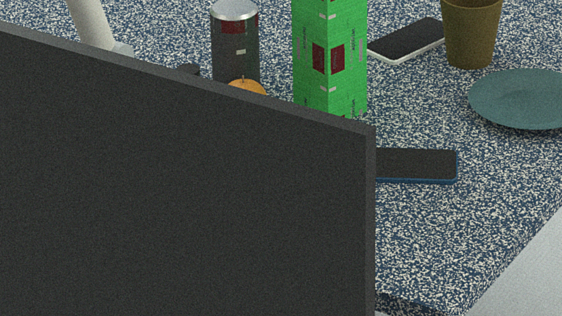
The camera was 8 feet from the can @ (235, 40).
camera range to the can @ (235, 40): 8 feet
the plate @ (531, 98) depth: 8.1 feet
